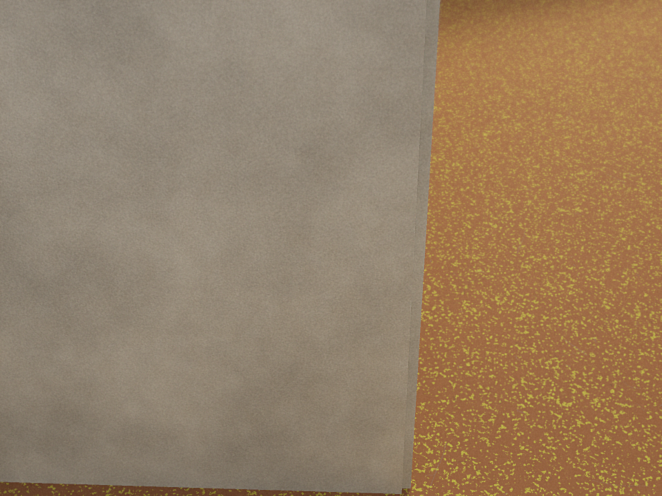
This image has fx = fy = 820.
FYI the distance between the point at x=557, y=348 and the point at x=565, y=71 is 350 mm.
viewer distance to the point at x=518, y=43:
740 mm.
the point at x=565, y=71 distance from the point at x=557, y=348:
350 mm.
